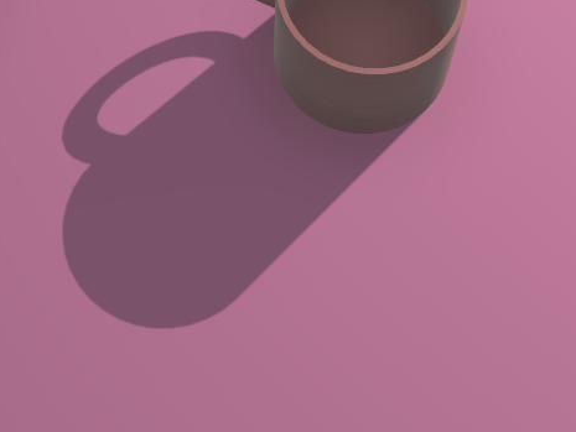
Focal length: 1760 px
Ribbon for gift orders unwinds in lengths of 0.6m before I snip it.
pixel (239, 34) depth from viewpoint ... 0.908m.
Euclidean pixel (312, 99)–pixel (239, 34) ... 0.064m.
